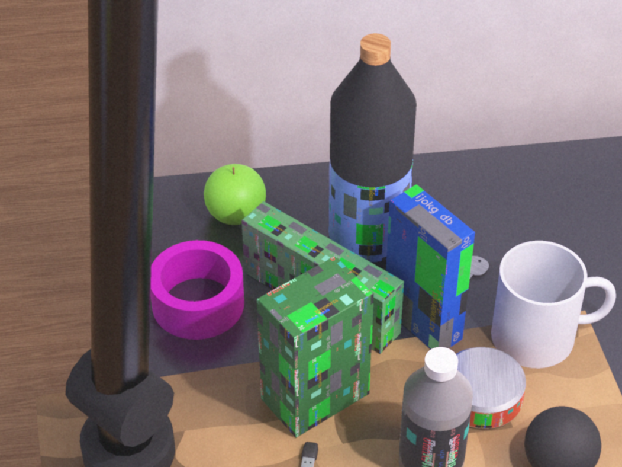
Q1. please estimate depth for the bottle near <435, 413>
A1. 135.6 centimeters

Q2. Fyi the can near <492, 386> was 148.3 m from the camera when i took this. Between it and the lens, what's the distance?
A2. It looks closer to 148.3 centimeters, so I'd double-check that 148.3 m.

